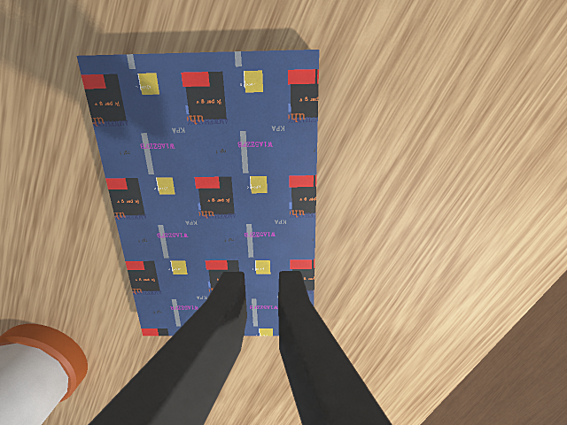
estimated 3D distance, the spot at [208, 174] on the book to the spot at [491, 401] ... 192 cm
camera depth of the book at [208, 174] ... 20 cm
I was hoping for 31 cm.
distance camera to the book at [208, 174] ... 20 cm
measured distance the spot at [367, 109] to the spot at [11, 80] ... 26 cm
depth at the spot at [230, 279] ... 11 cm
